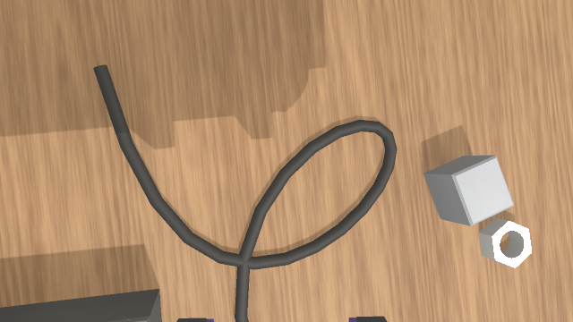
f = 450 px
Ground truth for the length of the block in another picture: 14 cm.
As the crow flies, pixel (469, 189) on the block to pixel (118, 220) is 15 cm.
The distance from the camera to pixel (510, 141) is 22 cm.
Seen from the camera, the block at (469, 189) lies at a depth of 18 cm.
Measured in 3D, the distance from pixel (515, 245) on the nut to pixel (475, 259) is 2 cm.
